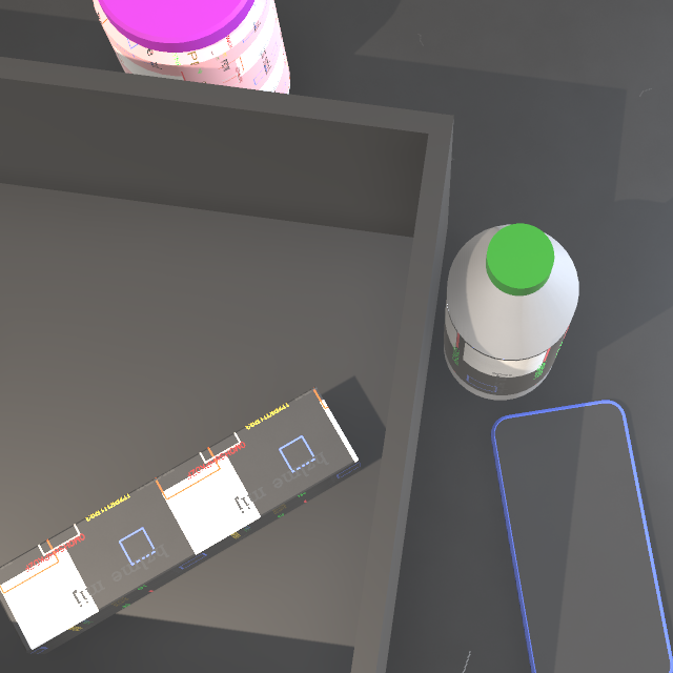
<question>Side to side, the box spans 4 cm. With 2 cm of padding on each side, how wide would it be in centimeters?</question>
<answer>8</answer>
